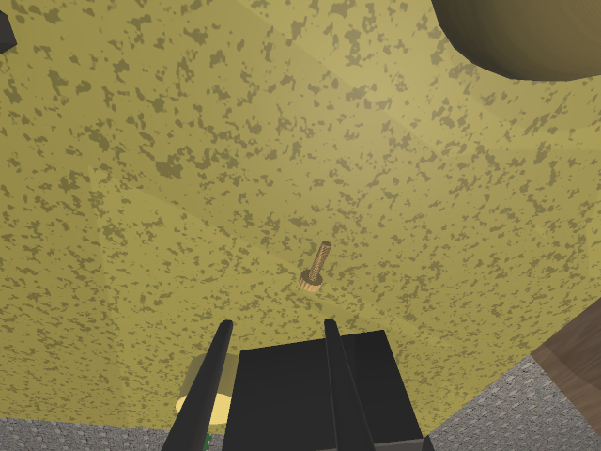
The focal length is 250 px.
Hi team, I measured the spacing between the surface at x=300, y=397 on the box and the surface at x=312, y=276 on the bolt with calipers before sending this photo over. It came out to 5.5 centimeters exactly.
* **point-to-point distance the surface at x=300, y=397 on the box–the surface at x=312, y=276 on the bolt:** 5.5 centimeters.
